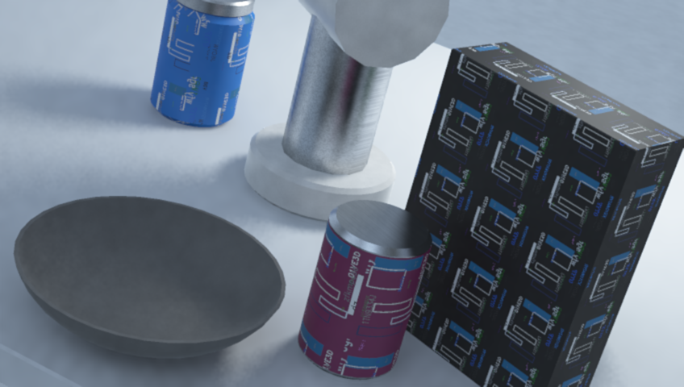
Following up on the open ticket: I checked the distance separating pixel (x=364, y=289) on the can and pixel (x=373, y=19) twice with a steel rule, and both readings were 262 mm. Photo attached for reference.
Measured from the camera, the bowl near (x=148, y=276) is 929 mm away.
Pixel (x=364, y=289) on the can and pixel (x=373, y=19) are 262 mm apart.
